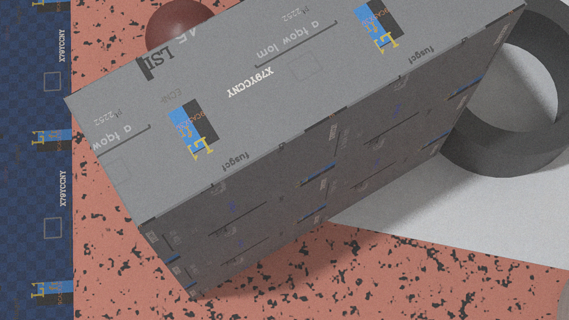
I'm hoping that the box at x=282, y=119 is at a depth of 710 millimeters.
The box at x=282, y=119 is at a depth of 323 millimeters.
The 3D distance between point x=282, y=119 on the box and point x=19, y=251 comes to 1242 millimeters.
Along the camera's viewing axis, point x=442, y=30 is 333 millimeters out.
